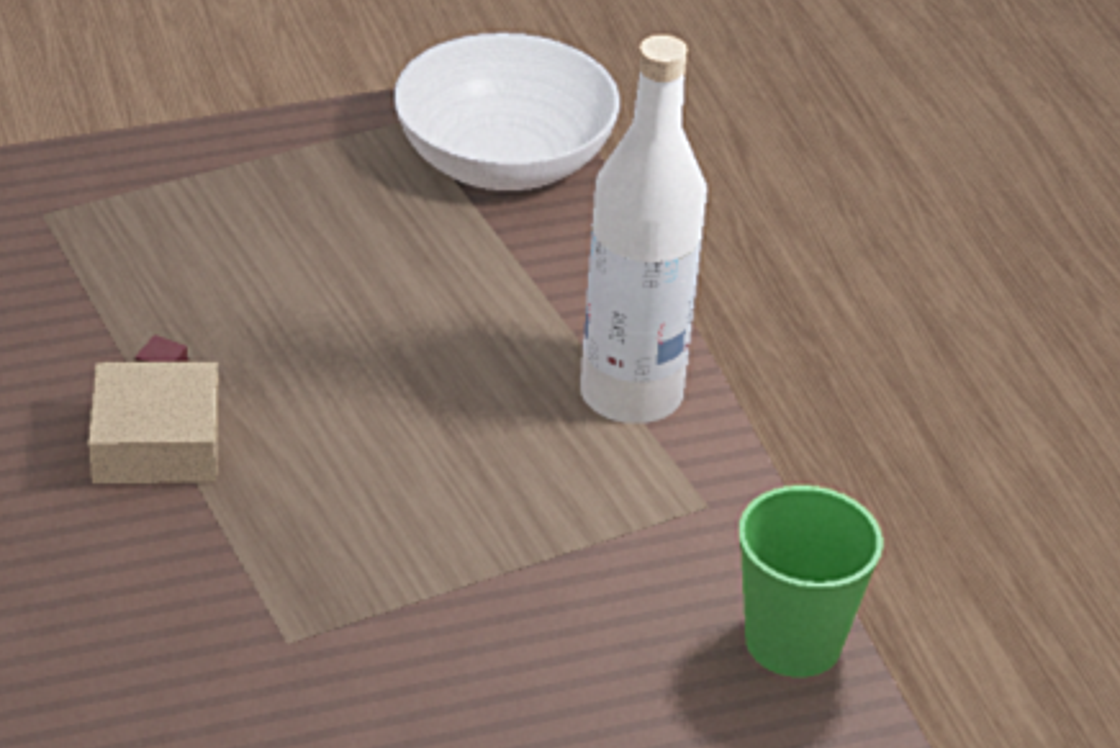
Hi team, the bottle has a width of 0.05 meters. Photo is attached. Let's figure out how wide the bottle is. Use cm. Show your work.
Physical size ≈ 5.0 cm, as given
There's nothing to calculate: the width is 5.0 cm.
